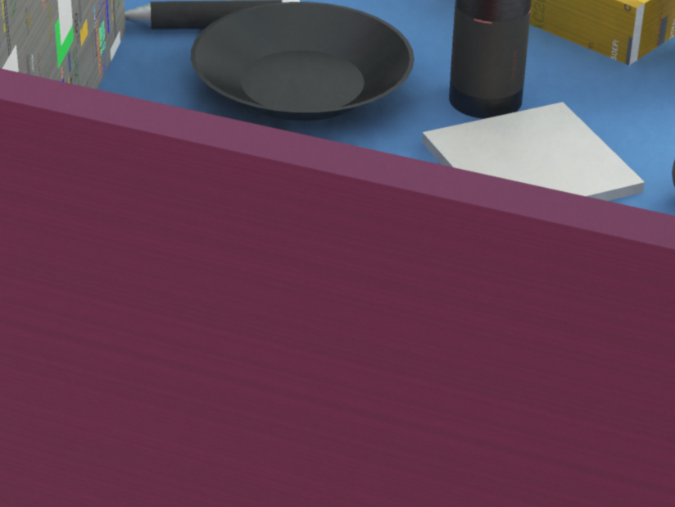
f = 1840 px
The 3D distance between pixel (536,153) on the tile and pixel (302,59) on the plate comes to 0.186 metres.
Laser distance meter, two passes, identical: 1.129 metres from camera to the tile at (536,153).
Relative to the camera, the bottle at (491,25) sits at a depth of 1.135 metres.
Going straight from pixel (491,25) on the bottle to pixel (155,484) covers 0.467 metres.
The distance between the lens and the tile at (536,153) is 1.129 metres.
